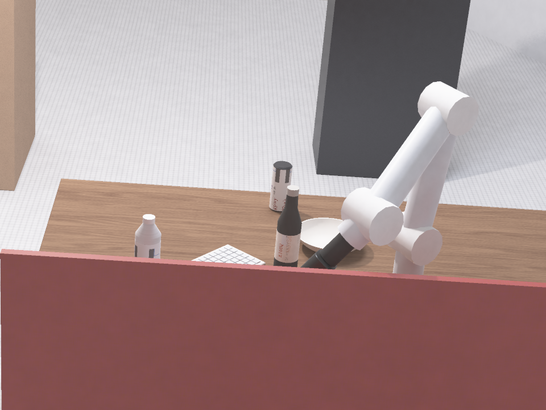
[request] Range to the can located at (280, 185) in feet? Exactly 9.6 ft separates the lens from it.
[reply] 9.6 ft
